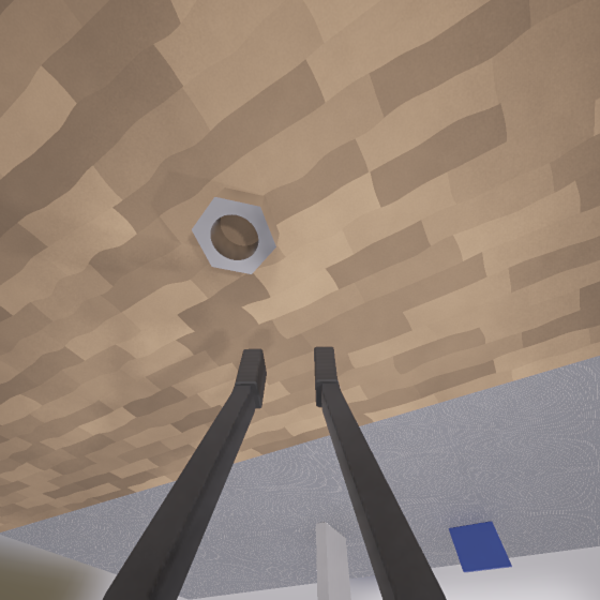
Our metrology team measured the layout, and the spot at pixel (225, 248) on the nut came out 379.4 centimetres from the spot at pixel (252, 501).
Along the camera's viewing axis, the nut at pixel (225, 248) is 17.8 centimetres out.
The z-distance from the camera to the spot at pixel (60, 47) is 13.6 centimetres.
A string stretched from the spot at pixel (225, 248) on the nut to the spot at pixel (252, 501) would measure 379.4 centimetres.
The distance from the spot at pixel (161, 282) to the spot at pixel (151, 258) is 1.9 centimetres.
